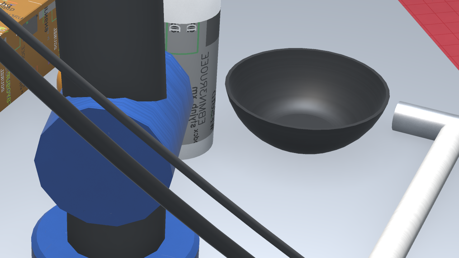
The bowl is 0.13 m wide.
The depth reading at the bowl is 1.22 m.
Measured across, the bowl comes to 0.13 m.
